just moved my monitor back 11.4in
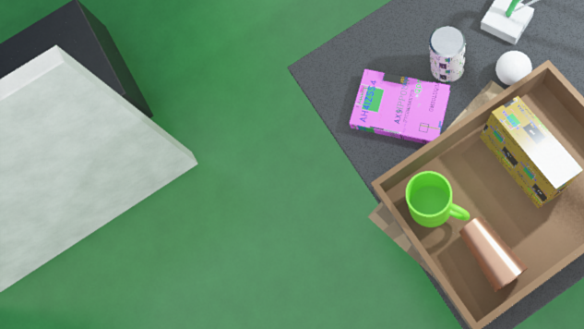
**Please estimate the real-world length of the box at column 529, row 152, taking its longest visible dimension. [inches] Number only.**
6.9

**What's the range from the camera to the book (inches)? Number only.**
48.1

